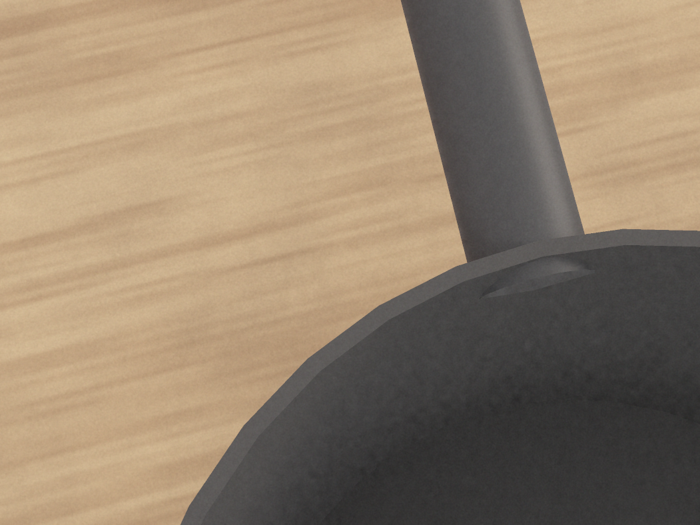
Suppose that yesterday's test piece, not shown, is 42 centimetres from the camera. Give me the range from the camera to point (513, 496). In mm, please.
roughly 255 mm
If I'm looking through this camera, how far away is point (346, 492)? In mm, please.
roughly 256 mm
